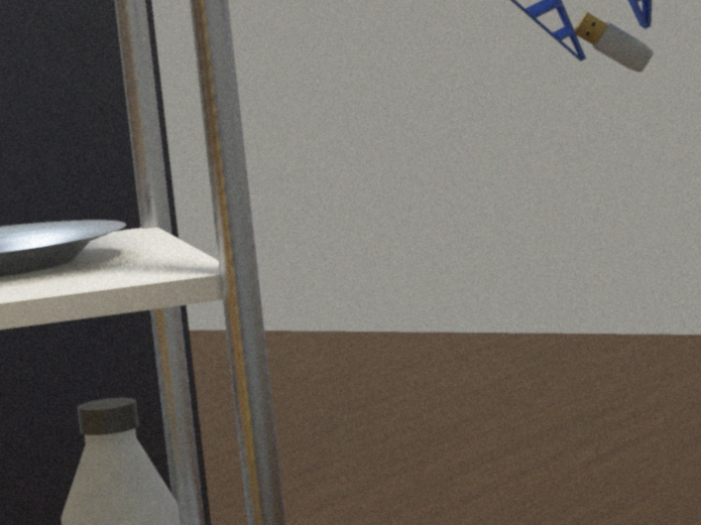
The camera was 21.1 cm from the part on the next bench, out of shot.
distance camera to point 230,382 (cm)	582.1
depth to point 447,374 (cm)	560.6
